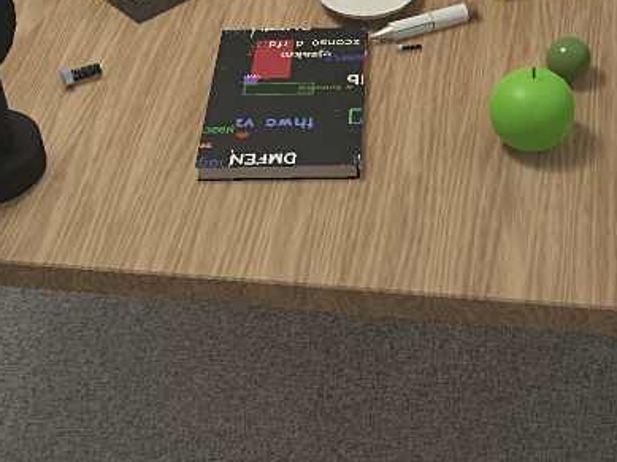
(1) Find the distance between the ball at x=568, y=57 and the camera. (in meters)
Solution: 1.159 m.
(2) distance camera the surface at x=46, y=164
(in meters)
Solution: 1.157 m.
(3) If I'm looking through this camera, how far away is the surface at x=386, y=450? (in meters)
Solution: 1.798 m.
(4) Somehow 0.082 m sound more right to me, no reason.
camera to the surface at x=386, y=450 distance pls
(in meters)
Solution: 1.798 m.
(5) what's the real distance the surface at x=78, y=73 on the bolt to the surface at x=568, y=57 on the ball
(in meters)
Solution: 0.44 m.
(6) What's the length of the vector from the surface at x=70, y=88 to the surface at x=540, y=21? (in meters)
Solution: 0.44 m.
